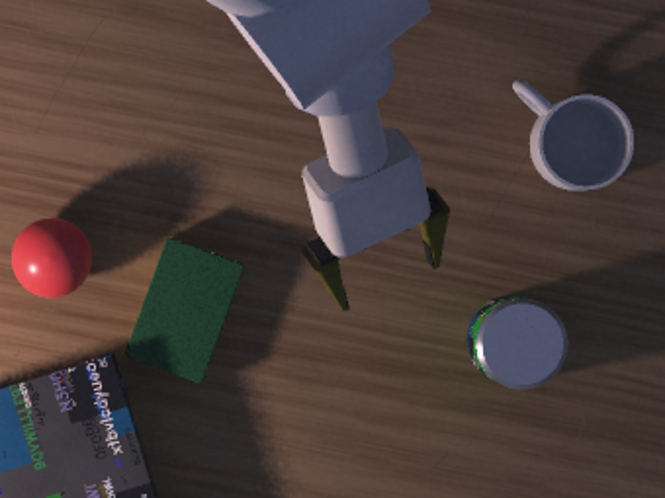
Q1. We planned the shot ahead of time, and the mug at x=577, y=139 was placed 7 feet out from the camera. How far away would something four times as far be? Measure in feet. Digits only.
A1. 28

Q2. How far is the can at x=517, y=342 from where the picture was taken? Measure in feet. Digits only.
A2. 6.7

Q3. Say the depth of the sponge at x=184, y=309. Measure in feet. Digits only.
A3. 6.9

